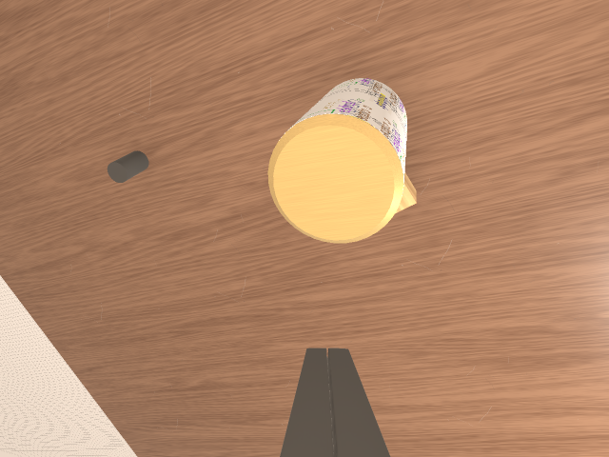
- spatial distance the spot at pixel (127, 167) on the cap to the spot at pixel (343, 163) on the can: 0.22 metres
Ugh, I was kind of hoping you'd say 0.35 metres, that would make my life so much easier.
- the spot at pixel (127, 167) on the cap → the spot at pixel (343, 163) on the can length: 0.22 metres
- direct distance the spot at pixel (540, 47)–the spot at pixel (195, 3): 0.23 metres
